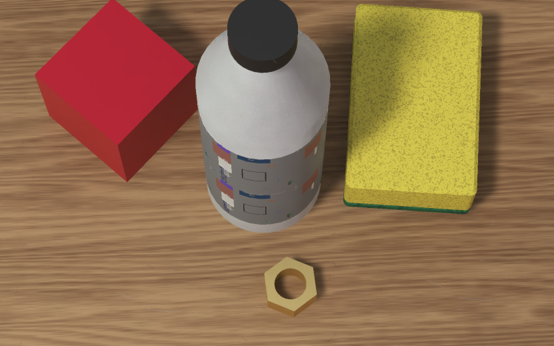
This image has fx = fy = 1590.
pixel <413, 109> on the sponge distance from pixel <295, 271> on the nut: 105mm
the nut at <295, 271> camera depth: 829mm
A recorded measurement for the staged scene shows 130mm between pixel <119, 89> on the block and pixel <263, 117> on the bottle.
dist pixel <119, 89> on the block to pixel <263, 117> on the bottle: 130mm
